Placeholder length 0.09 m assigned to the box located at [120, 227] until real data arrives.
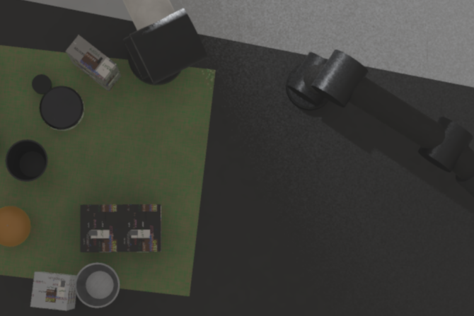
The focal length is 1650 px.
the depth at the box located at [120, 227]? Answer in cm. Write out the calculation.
True size ~ 15.3 cm
Endpoints: (80, 228), (160, 228)
Apparent size = 160 - 80 = 80 px
Depth = focal length * true size / apparent size = 1650 * 15.3 / 80 = 315.6 cm
